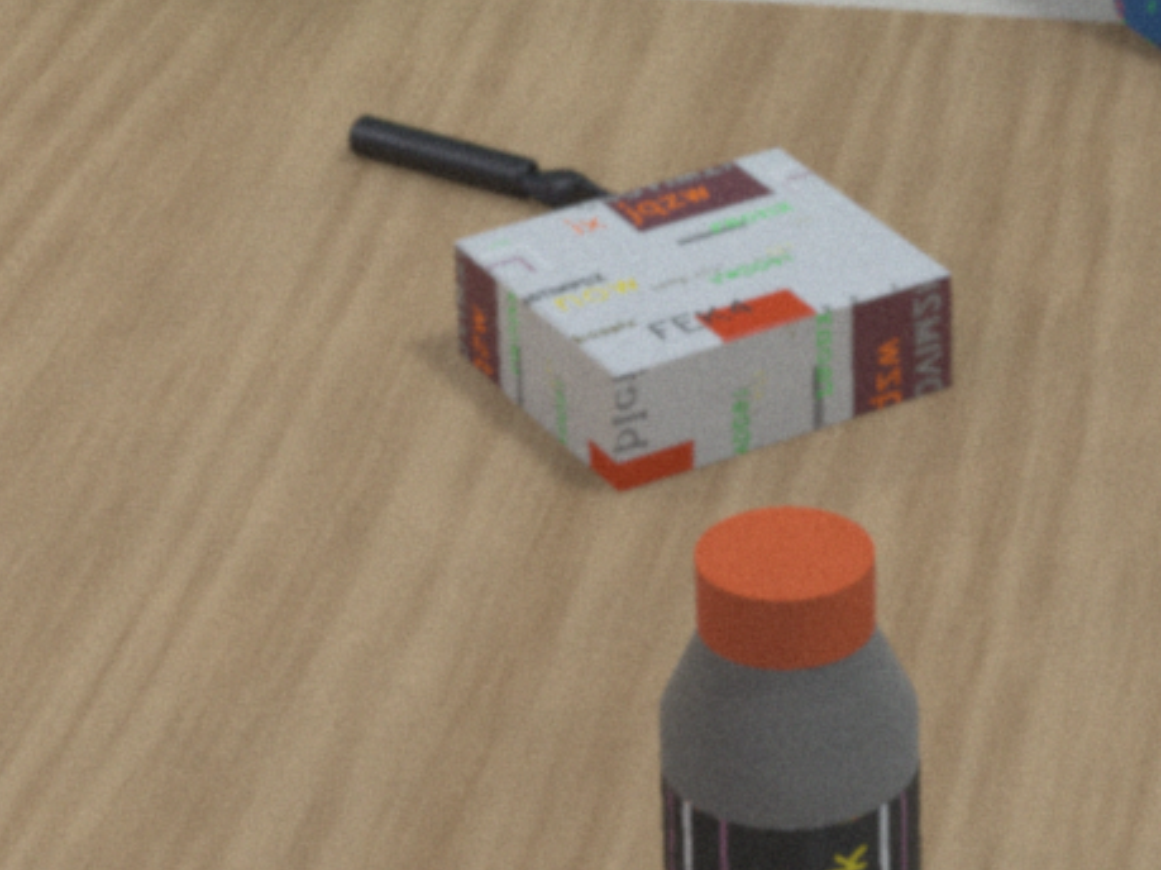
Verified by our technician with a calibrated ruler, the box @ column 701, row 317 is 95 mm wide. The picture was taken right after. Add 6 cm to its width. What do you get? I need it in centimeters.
15.5 cm

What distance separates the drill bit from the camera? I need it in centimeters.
about 119.8 cm

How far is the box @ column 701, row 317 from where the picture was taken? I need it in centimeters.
about 108.4 cm

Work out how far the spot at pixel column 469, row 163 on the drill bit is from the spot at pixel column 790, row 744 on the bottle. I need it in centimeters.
about 35.3 cm

